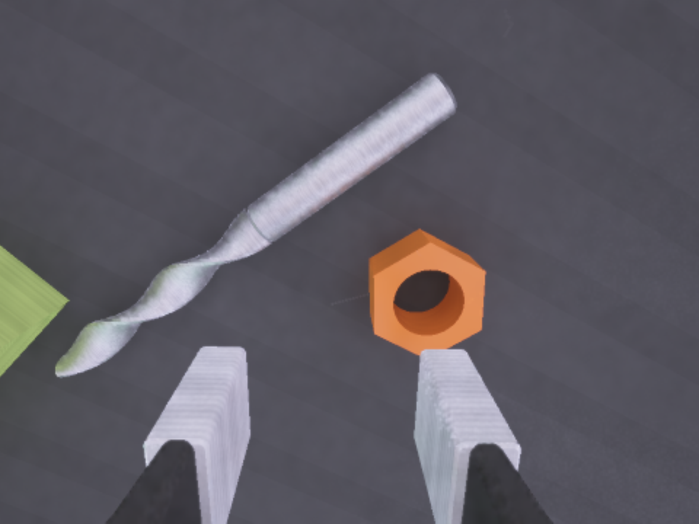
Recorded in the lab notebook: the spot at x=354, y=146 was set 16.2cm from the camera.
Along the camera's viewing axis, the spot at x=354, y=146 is 16.2cm out.
